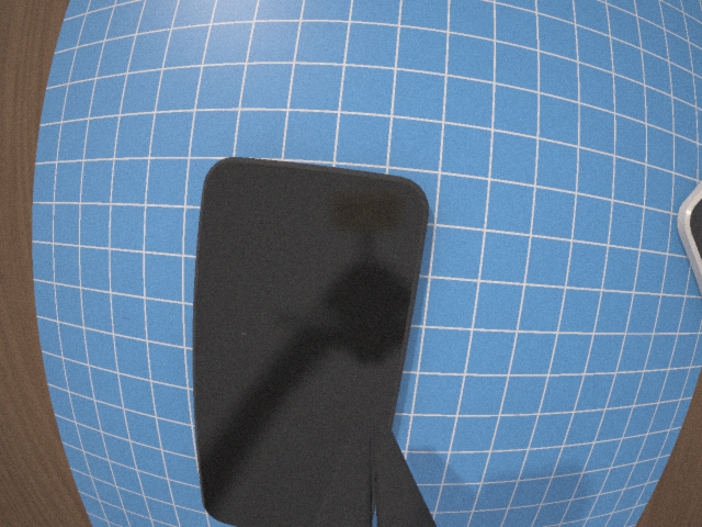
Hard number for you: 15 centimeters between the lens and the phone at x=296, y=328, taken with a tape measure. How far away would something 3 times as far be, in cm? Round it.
45
